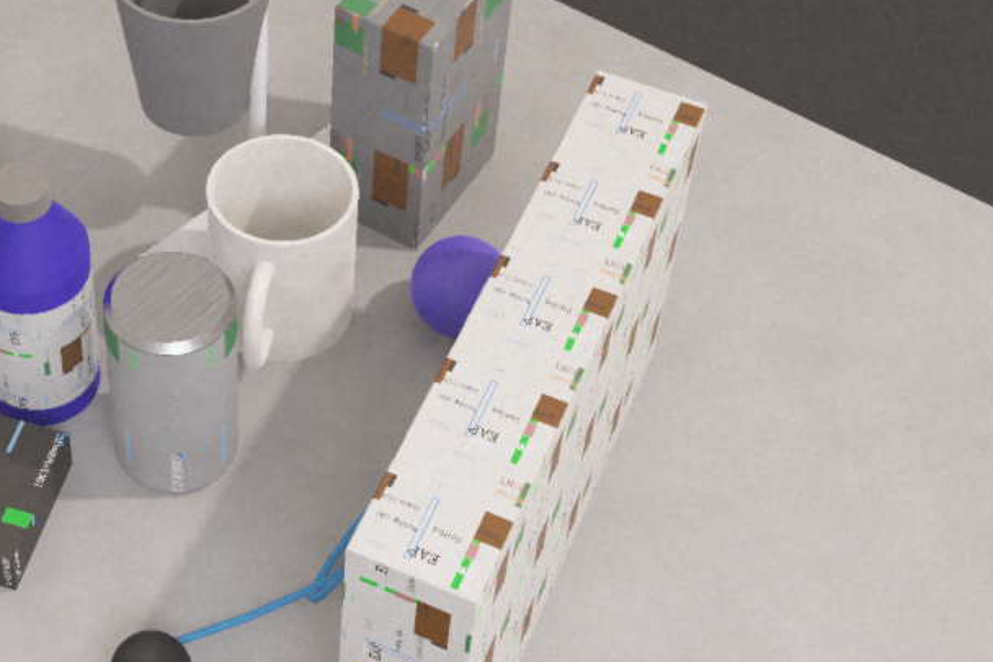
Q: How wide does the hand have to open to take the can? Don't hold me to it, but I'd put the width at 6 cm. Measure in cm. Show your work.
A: Distance ≈ 98.9 cm
Edges: (108, 373), (235, 371)
Size in pixels = √((235 - 108)² + (373 - 371)²) = 127 px
Focal length ≈ 2000 px
True size = distance · size in pixels / focal length = 98.9 · 127 / 2000 = 6.3 cm
